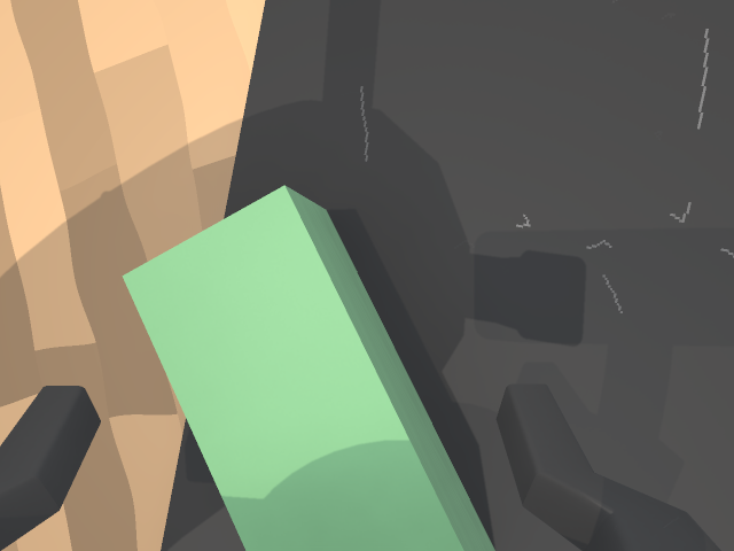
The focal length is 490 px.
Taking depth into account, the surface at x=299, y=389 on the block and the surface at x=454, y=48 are 11.1 centimetres apart.
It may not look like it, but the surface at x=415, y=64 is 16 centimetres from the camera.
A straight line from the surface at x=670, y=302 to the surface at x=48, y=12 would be 24 centimetres long.
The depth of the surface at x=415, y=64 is 16 centimetres.
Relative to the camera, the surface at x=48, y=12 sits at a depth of 18.1 centimetres.
